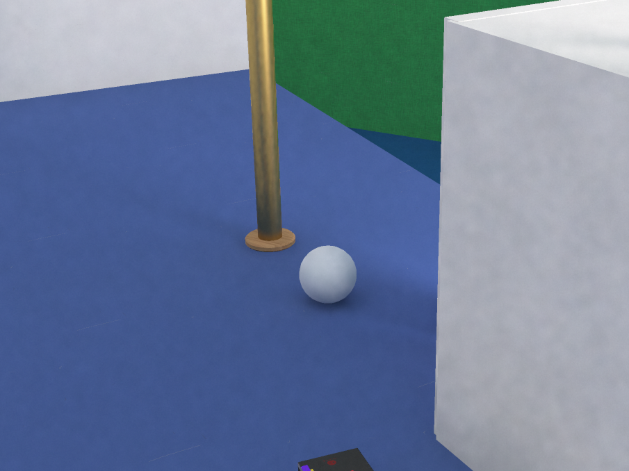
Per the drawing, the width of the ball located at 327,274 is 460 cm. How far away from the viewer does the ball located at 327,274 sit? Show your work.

460 cm can't be right, so I'll go by the picture.
Actual size ≈ 5.5 cm
Endpoints: (299, 274), (356, 274)
Size in pixels = 356 − 299 = 57 px
Focal length ≈ 1070 px
Distance = focal length × actual size ÷ size in pixels = 1070 × 5.5 ÷ 57 = 103.2 cm
